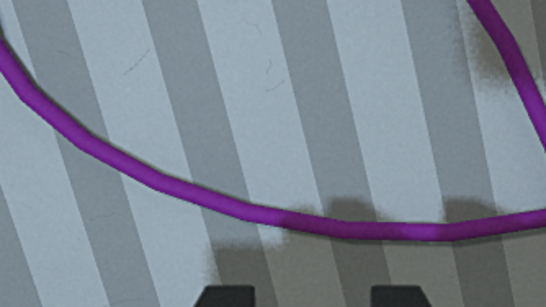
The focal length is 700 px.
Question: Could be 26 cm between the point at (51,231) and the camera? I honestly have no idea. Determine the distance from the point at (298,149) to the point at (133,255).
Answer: about 5.7 cm

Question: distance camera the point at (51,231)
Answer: about 20.7 cm

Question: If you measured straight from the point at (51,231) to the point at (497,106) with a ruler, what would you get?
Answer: about 13.1 cm

